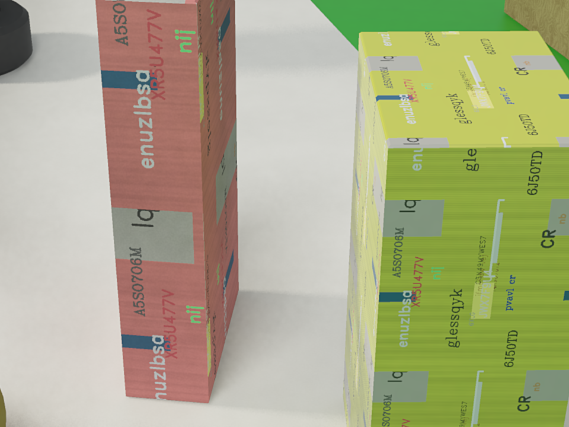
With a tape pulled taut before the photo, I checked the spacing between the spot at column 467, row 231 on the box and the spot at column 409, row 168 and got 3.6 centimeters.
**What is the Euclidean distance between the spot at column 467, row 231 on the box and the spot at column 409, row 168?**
3.6 centimeters

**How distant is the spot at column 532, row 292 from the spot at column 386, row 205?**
7.1 centimeters

